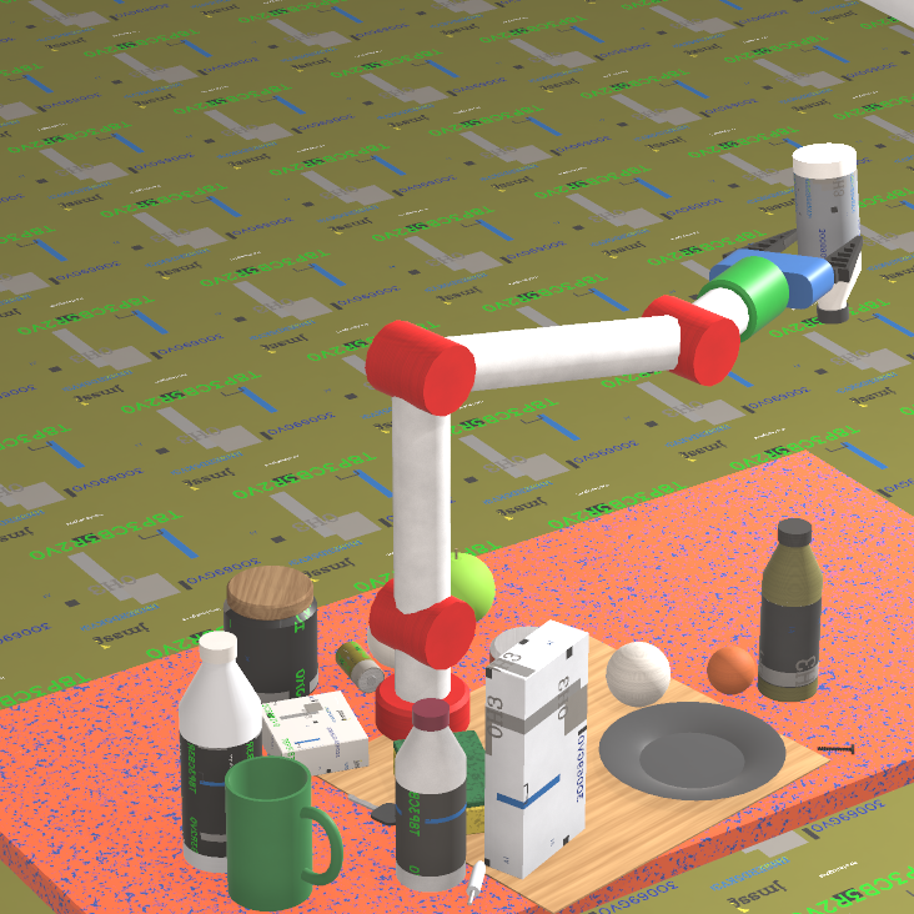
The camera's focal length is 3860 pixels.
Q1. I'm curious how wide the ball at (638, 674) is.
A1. 6cm

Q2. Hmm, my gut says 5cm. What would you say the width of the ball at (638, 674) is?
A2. 6cm

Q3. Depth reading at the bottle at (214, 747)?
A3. 308cm

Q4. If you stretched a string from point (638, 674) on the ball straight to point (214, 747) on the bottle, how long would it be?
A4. 43cm

